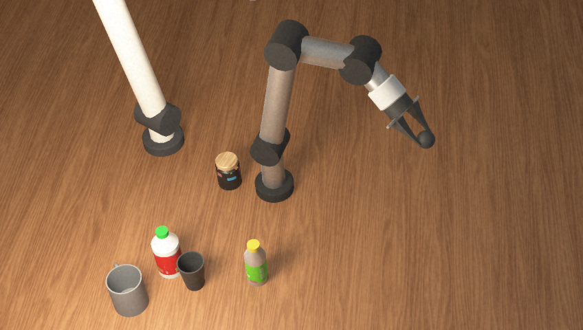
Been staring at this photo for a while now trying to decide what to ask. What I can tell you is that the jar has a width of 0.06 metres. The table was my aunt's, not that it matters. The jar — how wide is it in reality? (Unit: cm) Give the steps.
Physical size = 6.0 cm (from the question)
No estimate is needed, so the answer is 6.0 cm.
